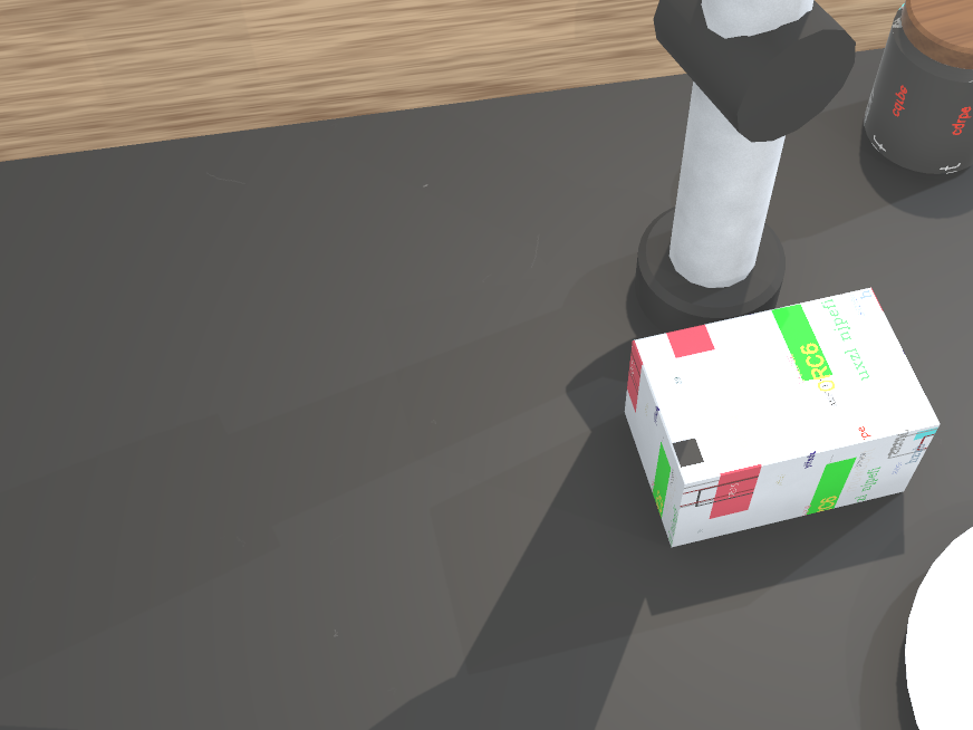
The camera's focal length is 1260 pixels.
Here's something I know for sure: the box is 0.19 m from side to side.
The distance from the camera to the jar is 0.945 m.
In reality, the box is 0.19 m wide.
